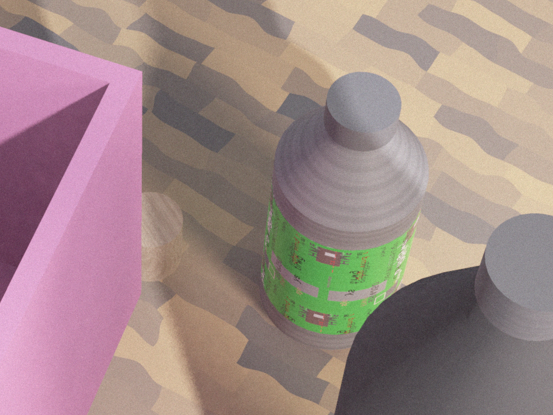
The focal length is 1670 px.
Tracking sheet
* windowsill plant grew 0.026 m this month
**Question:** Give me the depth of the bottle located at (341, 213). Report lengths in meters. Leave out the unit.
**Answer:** 0.68

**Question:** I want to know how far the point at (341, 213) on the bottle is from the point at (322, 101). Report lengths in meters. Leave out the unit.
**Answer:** 0.176

